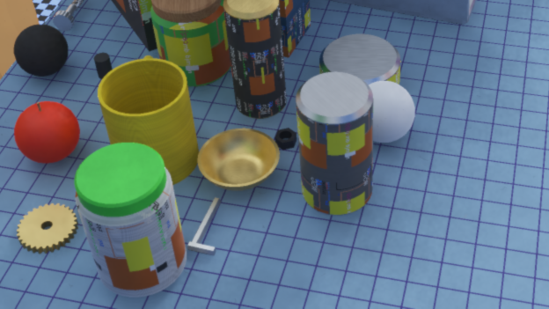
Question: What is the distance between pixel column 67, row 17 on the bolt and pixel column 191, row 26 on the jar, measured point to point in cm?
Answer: 20.5

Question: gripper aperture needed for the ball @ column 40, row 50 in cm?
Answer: 5.5

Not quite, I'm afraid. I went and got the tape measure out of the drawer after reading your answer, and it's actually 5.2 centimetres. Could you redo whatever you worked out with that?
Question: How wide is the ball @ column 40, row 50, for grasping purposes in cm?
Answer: 5.2

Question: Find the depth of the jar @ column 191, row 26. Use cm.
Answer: 85.8

